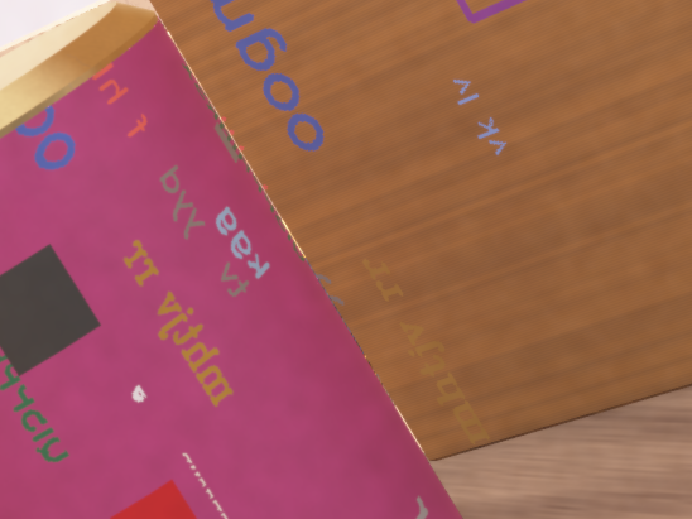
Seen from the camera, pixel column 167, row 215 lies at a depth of 36 centimetres.
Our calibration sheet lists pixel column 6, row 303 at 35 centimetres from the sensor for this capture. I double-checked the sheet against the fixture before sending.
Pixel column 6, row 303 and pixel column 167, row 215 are 2.5 centimetres apart.
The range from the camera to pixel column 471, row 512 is 45.9 centimetres.
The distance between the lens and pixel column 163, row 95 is 36.6 centimetres.
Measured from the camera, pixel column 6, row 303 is 35 centimetres away.
